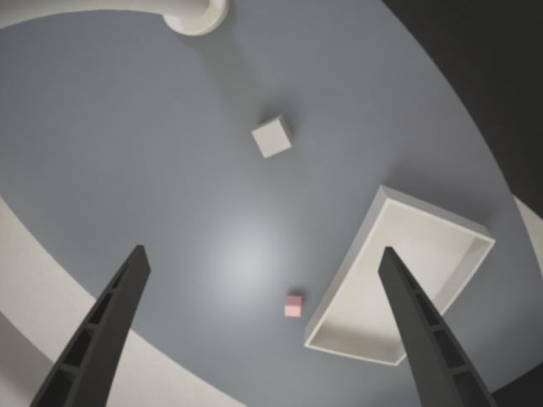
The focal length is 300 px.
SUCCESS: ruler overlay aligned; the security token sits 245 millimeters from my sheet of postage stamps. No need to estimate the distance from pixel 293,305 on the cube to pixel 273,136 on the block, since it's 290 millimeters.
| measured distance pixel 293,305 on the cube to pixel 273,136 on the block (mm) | 290 |
